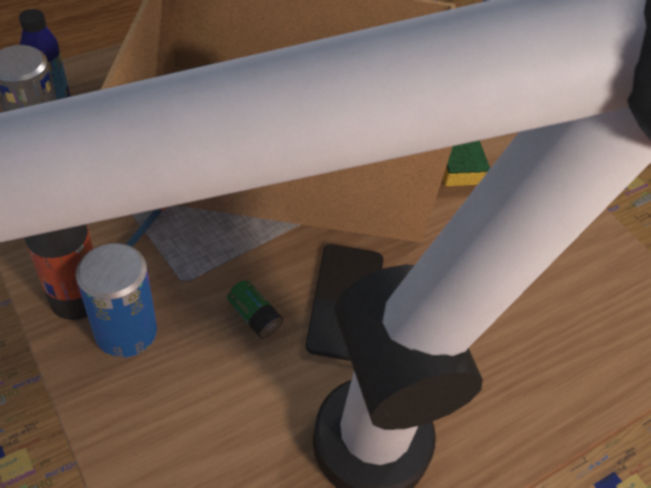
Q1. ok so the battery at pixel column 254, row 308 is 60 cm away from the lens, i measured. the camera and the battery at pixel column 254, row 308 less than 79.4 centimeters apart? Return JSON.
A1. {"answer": true}

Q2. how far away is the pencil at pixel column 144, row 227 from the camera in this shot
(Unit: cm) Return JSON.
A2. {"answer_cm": 66.1}

